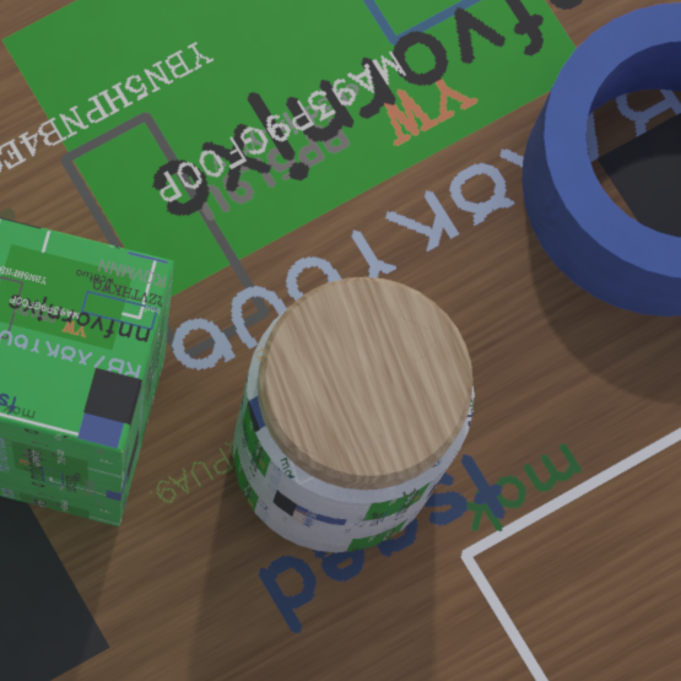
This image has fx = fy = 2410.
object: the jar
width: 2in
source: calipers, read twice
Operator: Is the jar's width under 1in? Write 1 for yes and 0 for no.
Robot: 0
